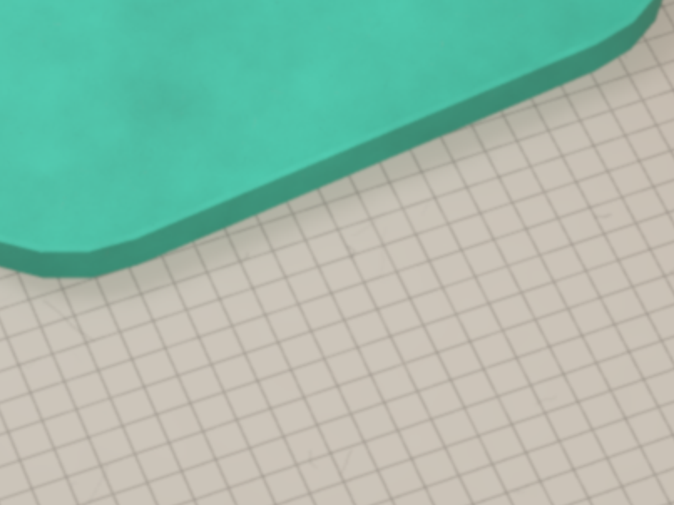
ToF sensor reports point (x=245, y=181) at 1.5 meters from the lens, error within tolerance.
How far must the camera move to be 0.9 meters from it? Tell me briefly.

That would be 0.6 meters.

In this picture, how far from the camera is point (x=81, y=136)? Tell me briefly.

The camera sees point (x=81, y=136) at a depth of 1.51 meters.

